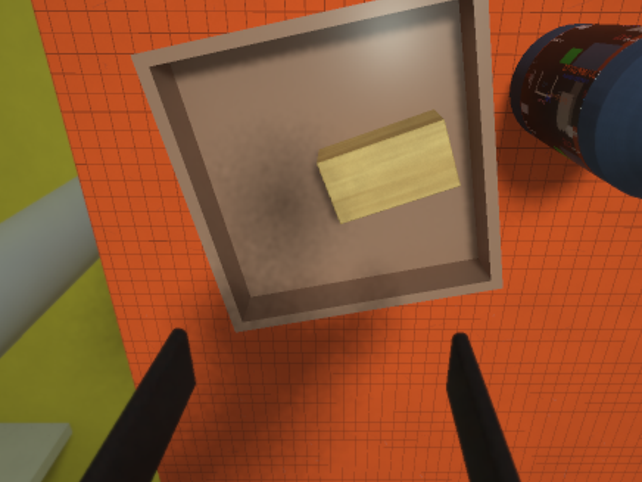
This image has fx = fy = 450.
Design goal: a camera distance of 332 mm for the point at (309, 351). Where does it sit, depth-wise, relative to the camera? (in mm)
Along the camera's viewing axis, the point at (309, 351) is 295 mm out.

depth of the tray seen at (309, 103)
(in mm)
The distance between the lens and the tray seen at (309, 103) is 220 mm.

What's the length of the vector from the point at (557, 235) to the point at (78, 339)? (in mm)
In the real scene, the point at (557, 235) and the point at (78, 339) are separated by 1413 mm, point to point.

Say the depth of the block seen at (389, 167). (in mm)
The block seen at (389, 167) sits 207 mm from the camera.

